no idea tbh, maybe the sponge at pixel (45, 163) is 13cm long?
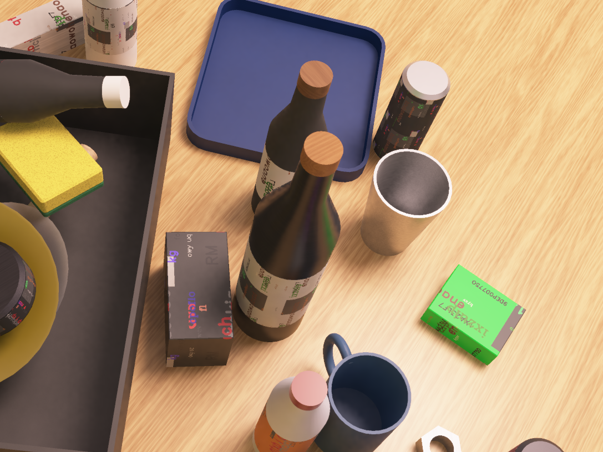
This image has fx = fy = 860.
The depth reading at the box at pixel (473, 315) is 90cm.
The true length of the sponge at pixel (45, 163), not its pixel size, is 10cm.
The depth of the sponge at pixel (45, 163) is 82cm.
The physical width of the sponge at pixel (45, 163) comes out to 7cm.
